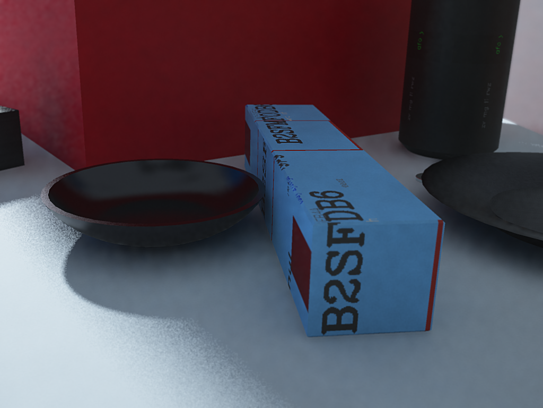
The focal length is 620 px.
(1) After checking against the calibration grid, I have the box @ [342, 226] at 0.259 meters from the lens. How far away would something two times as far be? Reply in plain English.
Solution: That comes to 0.518 meters.
